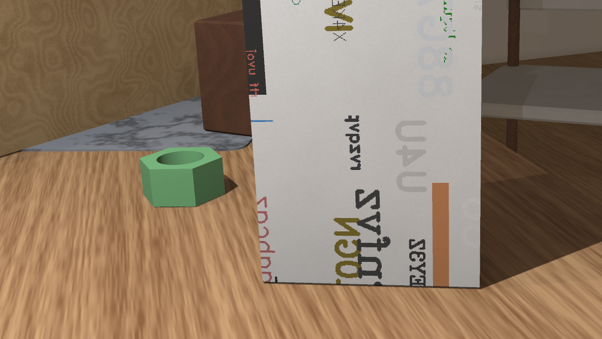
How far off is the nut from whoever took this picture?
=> Approx. 36.9 centimetres
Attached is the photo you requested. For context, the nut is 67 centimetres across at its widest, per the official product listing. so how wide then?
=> 67 centimetres can't be right. It looks like about 3.5 centimetres.
